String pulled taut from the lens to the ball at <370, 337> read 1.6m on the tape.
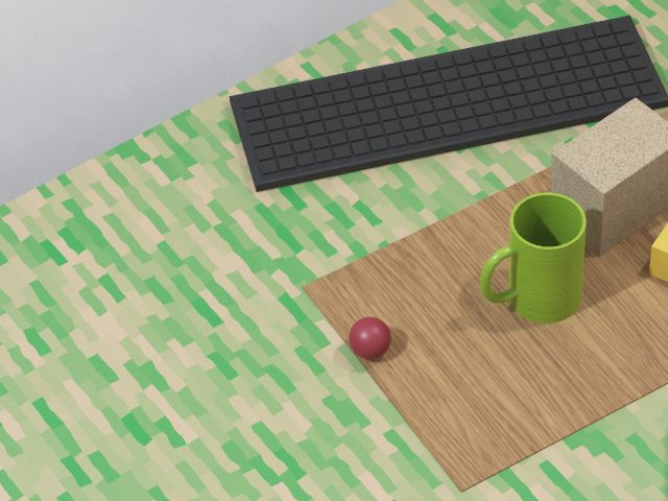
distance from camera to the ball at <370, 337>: 1.6m.
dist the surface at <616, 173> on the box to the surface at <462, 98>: 0.2m.
